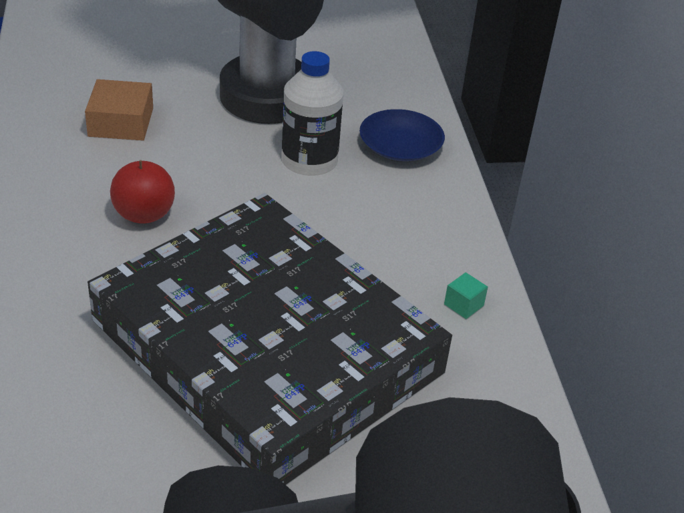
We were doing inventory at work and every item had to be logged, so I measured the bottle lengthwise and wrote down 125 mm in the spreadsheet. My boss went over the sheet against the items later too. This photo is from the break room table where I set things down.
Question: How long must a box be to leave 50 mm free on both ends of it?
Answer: 225 mm

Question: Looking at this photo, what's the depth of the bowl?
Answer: 1133 mm

